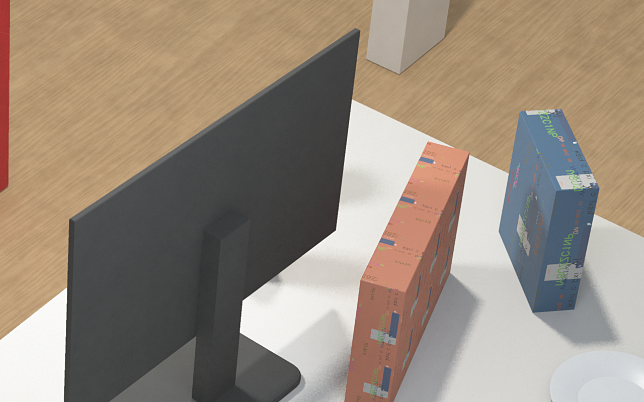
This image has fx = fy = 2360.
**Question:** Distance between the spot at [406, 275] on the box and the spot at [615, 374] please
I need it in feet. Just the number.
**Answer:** 1.2

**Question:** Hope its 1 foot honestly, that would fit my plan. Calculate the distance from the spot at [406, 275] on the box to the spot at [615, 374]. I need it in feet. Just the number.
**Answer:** 1.2

